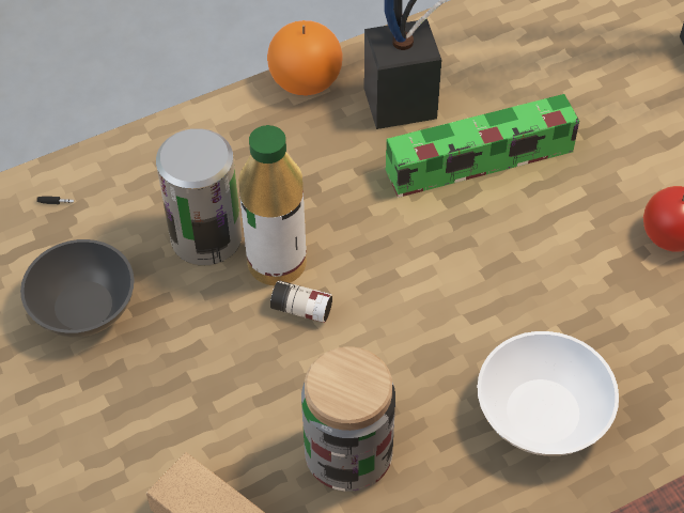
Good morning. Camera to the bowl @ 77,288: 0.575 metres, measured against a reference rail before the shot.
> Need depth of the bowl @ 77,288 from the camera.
0.575 metres
